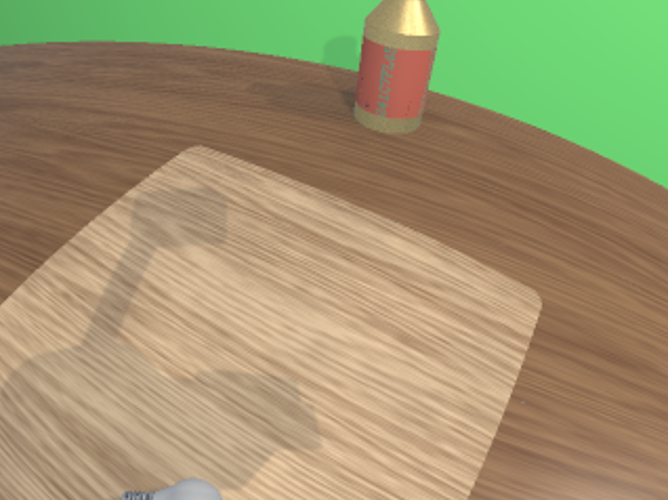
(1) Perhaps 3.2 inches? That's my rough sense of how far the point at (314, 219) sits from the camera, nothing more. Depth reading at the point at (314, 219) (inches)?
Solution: Roughly 11.4 inches.
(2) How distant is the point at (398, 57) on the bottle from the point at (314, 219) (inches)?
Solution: About 5.9 inches.
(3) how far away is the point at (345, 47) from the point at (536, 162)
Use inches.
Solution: approx 11.2 inches
